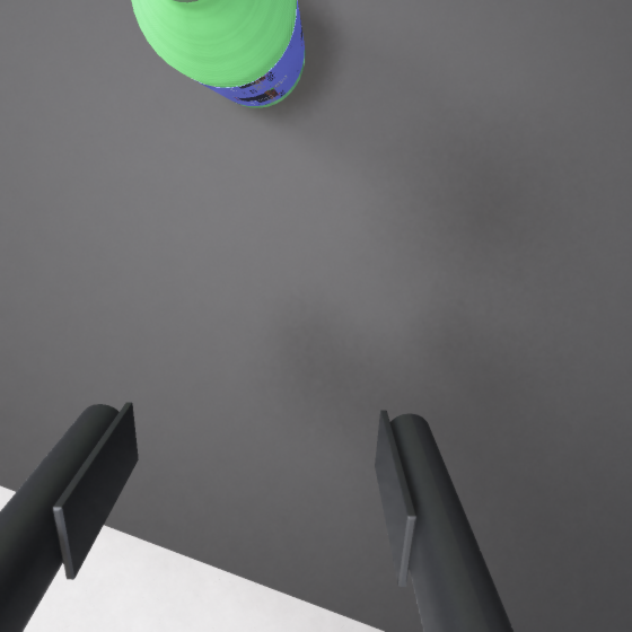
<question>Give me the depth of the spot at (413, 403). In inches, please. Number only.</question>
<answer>15.6</answer>
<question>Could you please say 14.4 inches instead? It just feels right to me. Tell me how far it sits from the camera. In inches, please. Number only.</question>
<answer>15.6</answer>
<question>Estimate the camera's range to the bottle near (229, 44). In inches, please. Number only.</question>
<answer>7.1</answer>
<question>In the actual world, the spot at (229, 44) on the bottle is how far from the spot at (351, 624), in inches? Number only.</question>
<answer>24.9</answer>
